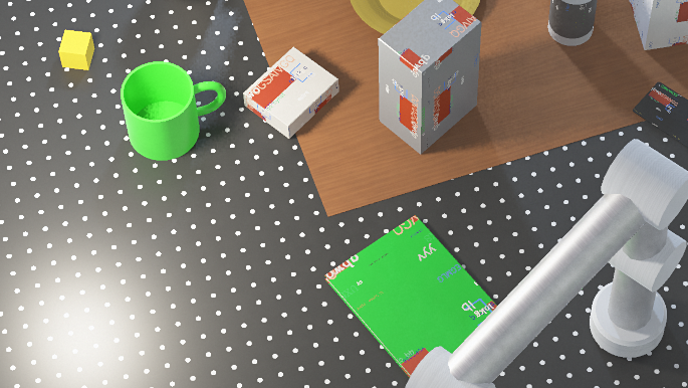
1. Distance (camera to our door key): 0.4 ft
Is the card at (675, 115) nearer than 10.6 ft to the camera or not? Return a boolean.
true
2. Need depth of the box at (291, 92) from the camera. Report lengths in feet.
about 7.8 ft
